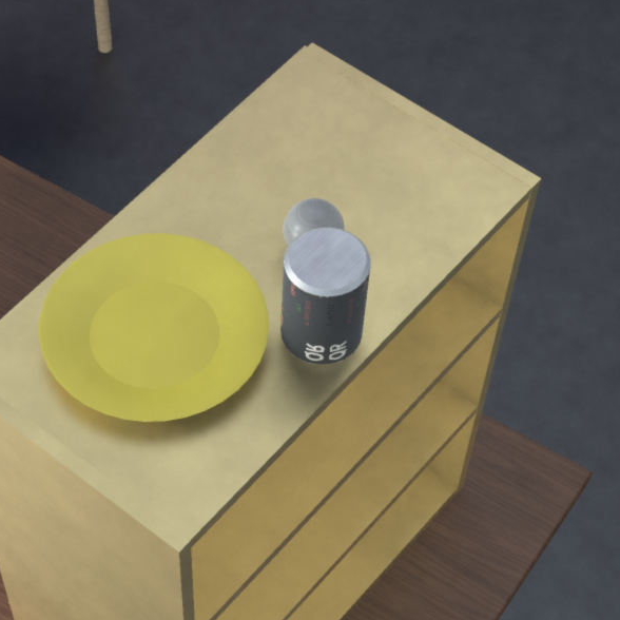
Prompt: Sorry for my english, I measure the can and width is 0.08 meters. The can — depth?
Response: 1.5 meters.

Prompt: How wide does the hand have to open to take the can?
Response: 0.08 meters.

